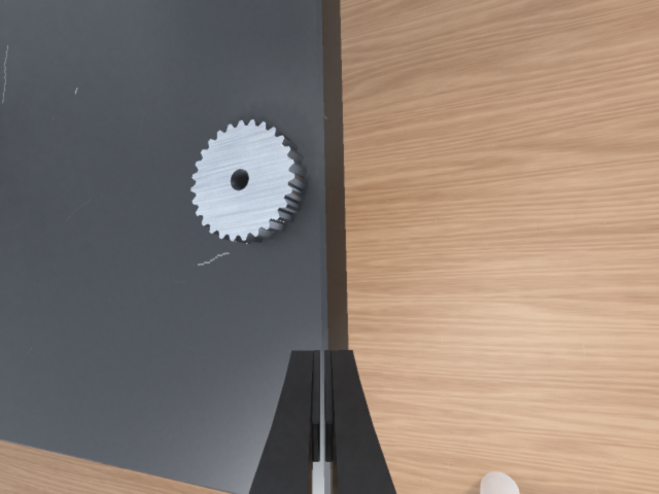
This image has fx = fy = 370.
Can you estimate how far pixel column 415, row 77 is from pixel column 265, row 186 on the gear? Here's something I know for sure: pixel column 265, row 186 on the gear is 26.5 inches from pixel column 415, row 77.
The answer is 26.5 inches.
